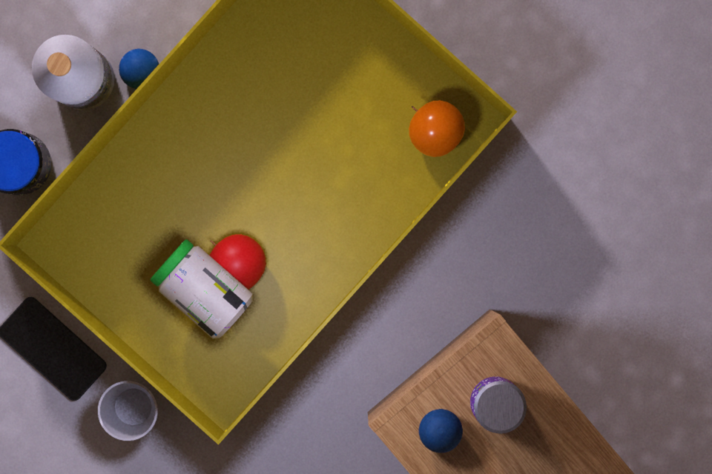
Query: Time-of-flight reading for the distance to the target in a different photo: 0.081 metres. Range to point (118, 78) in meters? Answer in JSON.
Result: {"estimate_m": 3.74}
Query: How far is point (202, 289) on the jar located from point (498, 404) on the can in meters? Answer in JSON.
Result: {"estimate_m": 0.48}
